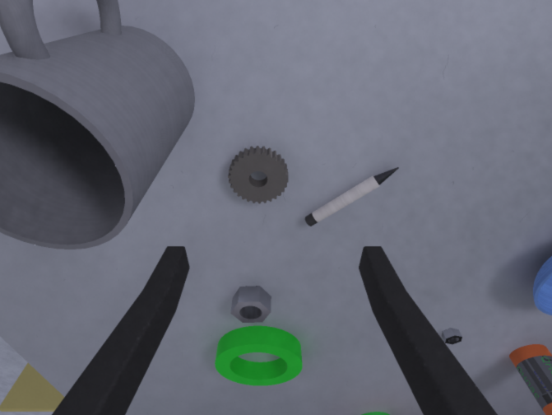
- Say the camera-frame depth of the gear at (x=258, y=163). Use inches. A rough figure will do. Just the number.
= 9
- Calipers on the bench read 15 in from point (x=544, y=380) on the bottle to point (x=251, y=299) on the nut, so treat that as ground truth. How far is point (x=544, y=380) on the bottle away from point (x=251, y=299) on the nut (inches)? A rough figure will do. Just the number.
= 15
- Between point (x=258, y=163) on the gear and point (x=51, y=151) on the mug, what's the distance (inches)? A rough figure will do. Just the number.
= 5
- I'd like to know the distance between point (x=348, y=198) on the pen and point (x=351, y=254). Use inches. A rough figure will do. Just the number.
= 3
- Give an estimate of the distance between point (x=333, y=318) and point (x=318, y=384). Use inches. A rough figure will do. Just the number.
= 7
